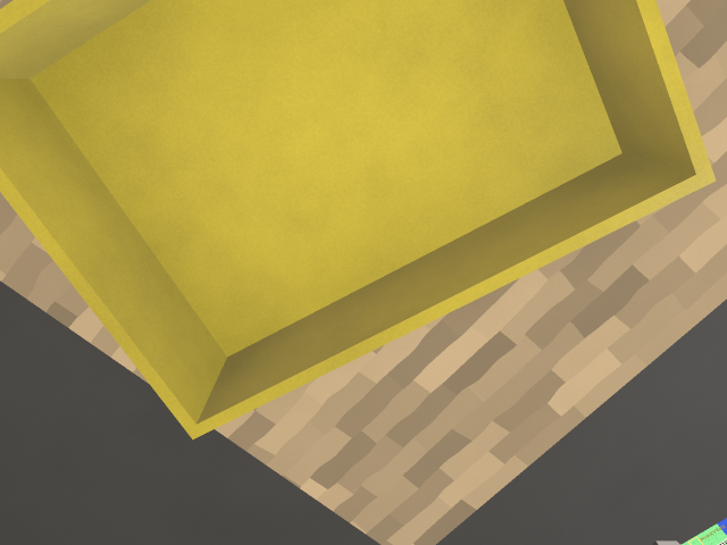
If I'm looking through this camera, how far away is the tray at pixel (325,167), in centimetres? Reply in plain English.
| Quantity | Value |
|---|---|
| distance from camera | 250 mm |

I'll go with the given 25 centimetres.

